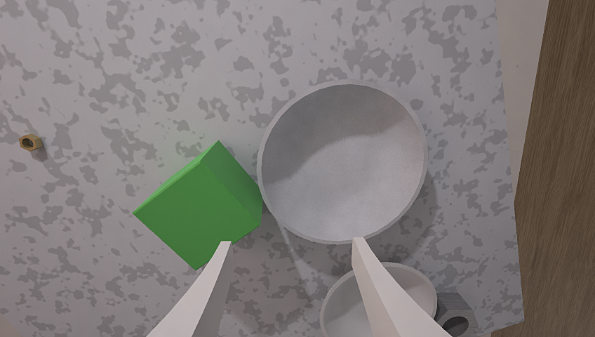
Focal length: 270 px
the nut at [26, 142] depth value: 18 centimeters
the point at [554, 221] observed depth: 139 centimeters
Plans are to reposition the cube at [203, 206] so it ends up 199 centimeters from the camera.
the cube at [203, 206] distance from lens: 15 centimeters
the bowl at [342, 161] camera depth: 20 centimeters
